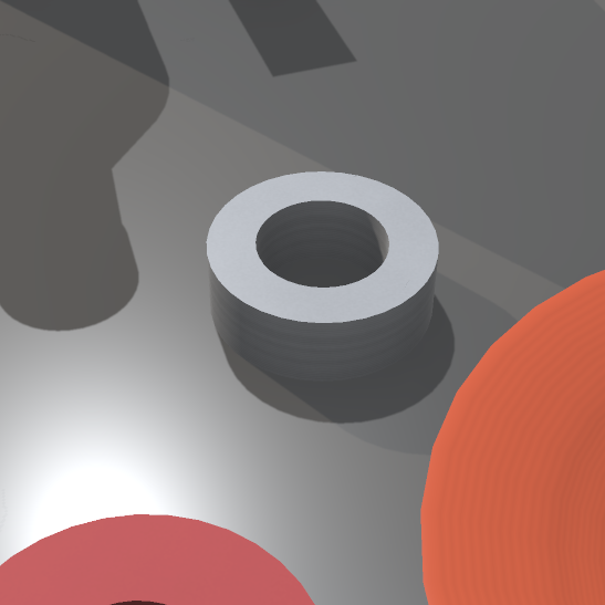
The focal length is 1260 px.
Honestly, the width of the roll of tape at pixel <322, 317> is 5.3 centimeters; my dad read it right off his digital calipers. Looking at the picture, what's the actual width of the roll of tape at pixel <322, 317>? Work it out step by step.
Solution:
True size = 5.3 cm, as given
No estimate is needed, so the answer is 5.3 cm.
